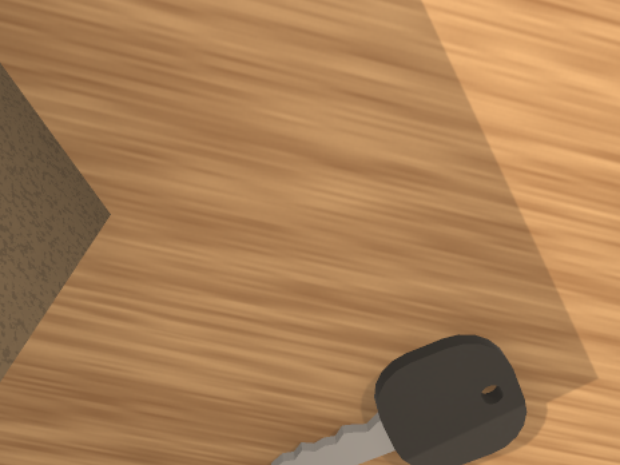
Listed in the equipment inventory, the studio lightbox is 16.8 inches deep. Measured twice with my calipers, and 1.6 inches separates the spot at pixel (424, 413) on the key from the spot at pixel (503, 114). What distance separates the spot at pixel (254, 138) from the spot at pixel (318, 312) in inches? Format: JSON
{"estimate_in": 1}
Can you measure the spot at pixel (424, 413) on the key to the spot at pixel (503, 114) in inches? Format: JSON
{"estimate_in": 1.6}
